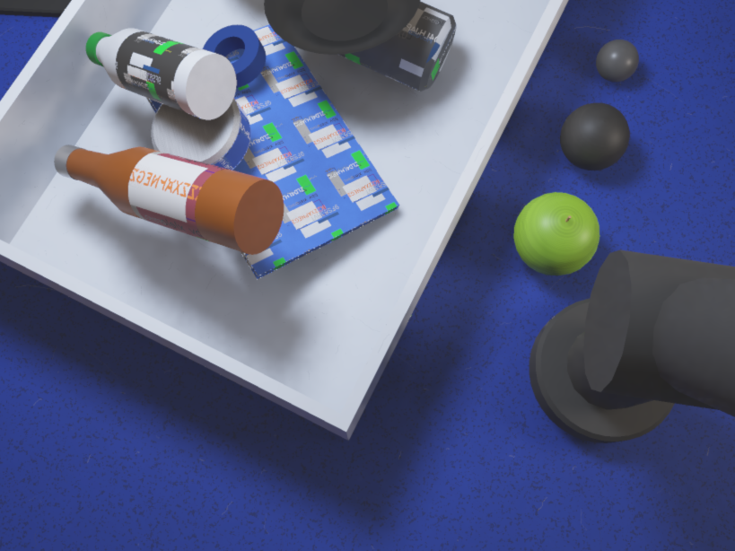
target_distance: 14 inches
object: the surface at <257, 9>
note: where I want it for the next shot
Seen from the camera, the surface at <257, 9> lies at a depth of 31.6 inches.
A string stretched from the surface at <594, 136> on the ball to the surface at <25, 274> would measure 22.5 inches.
